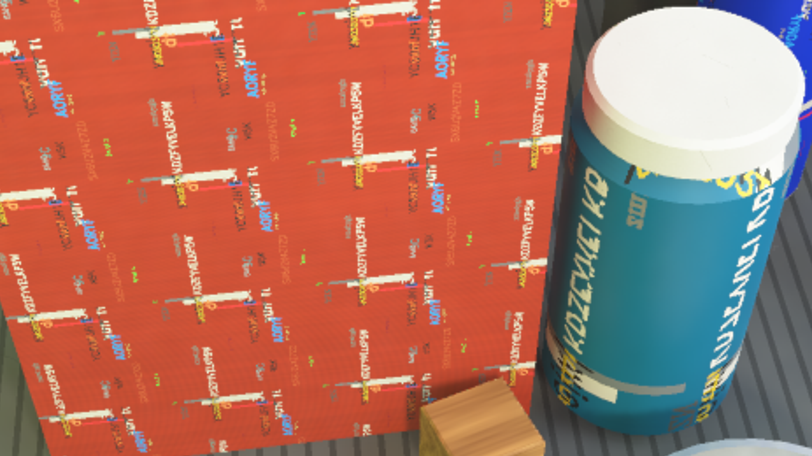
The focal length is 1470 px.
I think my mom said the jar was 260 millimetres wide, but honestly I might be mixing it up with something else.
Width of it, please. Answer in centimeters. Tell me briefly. Around 6.6 cm across.
